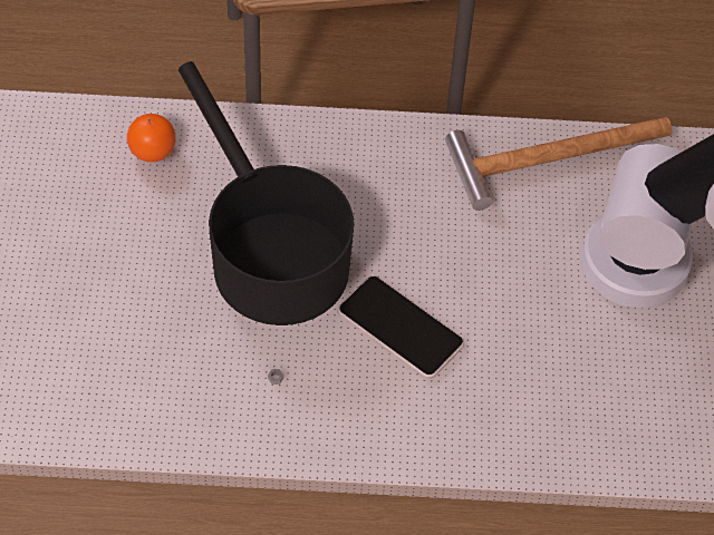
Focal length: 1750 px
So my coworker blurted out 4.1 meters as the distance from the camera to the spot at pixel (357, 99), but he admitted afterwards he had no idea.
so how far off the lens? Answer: It's roughly 3.45 meters from the lens.
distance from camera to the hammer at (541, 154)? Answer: The depth is 2.2 meters.
